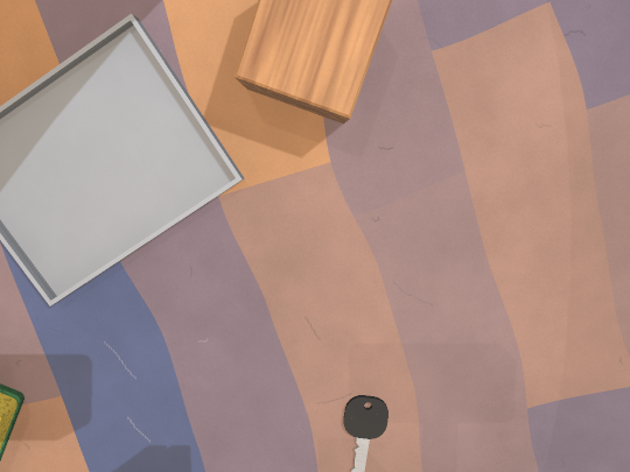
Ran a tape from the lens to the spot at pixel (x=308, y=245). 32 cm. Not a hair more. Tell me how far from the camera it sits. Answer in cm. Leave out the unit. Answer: 32
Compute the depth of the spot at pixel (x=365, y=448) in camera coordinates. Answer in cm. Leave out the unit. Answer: 33.5
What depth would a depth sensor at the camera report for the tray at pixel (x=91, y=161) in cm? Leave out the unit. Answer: 30.9
